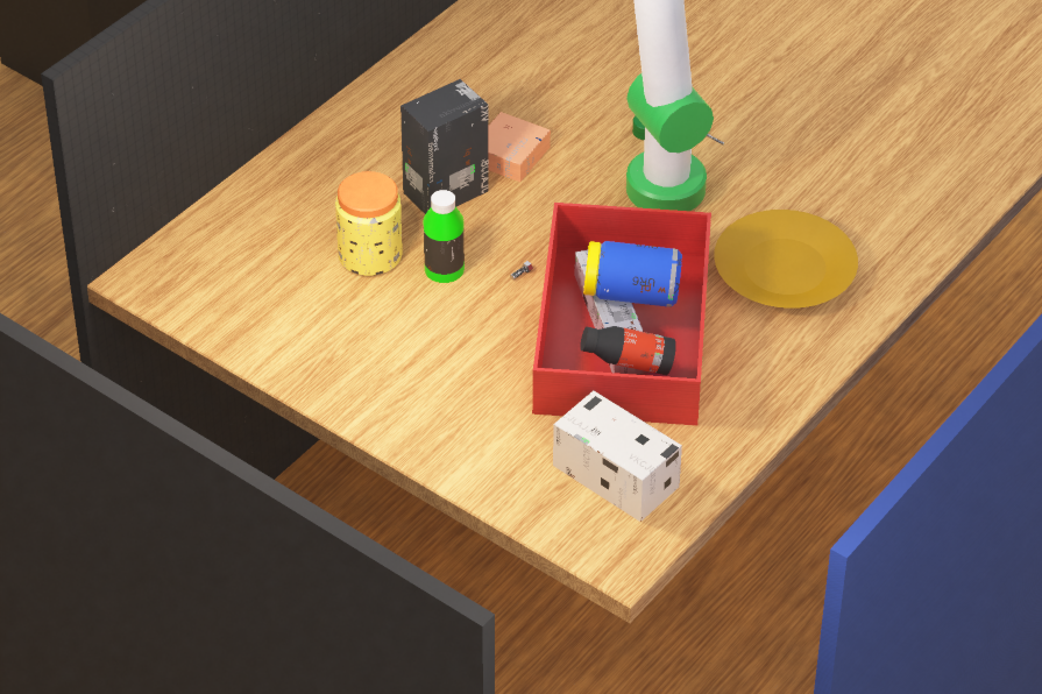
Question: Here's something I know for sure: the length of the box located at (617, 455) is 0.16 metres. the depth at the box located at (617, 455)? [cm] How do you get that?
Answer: True size = 16.0 cm (given)
Endpoints: (560, 419), (673, 491)
Size in pixels = √((673 - 560)² + (491 - 419)²) = 134 px
Focal length ≈ 2760 px
Distance = focal length · true size / size in pixels = 2760 · 16.0 / 134 = 329.6 cm
